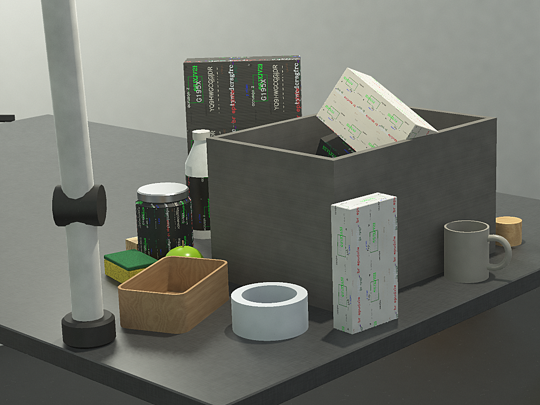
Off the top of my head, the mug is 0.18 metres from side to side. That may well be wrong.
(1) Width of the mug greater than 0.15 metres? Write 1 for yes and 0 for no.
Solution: 0
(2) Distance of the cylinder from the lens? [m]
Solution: 2.07
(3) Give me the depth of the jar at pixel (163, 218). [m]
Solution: 1.98
